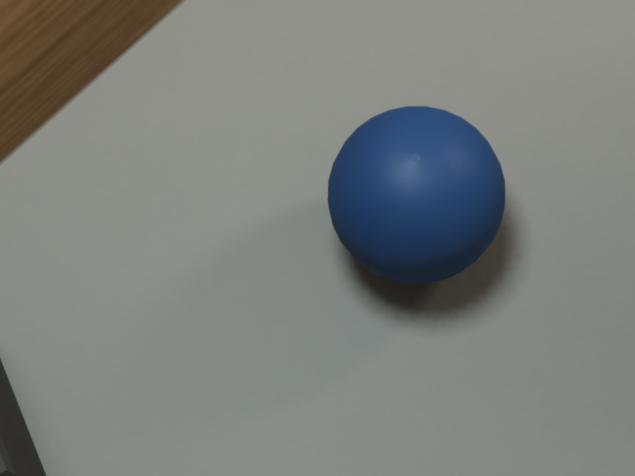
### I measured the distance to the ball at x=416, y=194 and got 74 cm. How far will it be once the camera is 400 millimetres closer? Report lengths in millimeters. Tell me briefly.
That comes to 340 millimetres.

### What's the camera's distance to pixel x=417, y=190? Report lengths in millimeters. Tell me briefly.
The depth is 740 millimetres.

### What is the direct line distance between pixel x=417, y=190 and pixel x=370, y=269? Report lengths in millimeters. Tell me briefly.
I get 43 millimetres.

